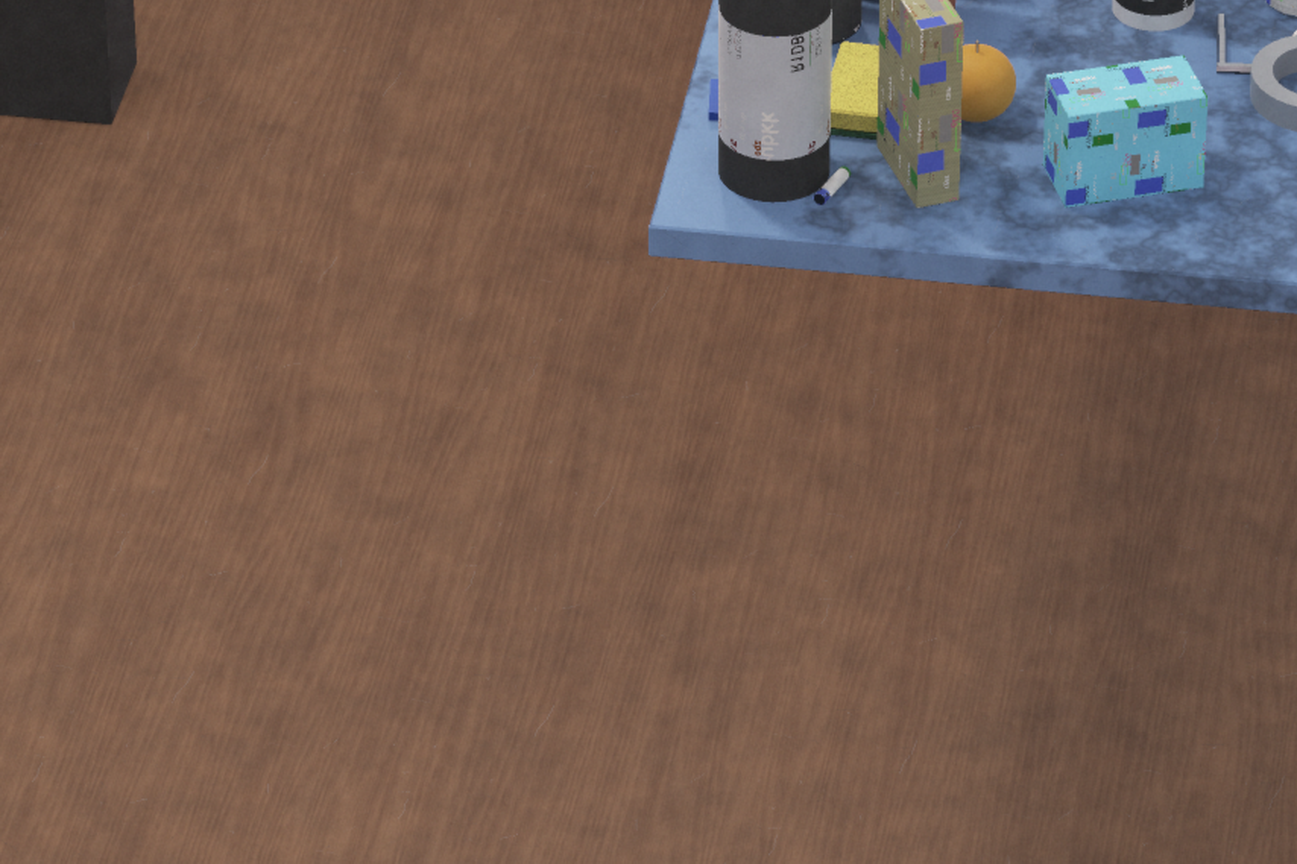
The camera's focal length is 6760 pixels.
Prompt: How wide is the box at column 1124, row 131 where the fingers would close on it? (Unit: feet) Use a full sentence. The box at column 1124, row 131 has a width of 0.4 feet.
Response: Edge to edge, the box at column 1124, row 131 spans 0.4 feet.

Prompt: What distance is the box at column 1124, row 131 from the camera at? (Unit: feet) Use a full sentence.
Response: The distance between the lens and the box at column 1124, row 131 is 16.4 feet.

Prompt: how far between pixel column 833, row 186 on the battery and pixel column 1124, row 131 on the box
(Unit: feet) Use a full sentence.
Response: Measured in 3D, the distance from pixel column 833, row 186 on the battery to pixel column 1124, row 131 on the box is 0.7 feet.

